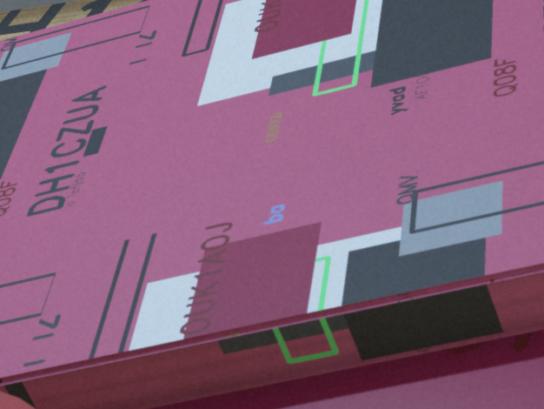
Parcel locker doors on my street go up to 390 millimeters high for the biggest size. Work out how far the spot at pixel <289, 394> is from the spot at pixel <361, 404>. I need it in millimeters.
15 millimeters
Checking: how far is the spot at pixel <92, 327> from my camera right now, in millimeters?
331 millimeters
